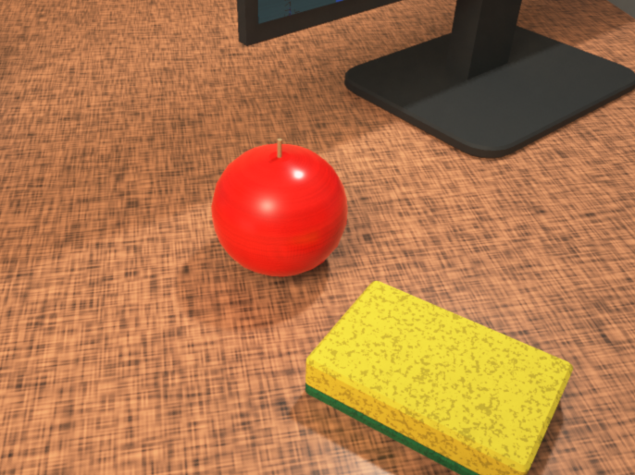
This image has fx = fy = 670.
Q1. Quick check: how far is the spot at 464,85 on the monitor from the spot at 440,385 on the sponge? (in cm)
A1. Roughly 33.8 centimeters.

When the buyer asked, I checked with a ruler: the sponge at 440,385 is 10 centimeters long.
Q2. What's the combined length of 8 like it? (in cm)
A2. 80 centimeters.

